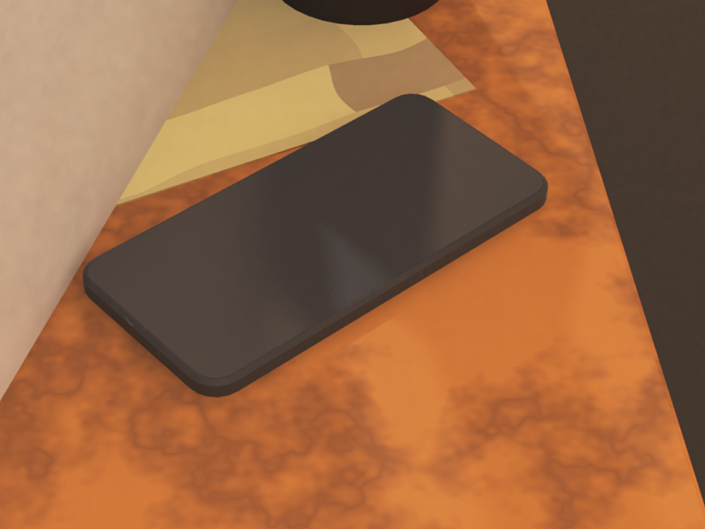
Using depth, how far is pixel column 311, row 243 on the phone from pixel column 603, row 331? About 10.3 cm.
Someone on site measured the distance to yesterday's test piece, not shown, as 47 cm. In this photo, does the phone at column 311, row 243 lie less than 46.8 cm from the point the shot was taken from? No.
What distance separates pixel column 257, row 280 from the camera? About 62.1 cm.
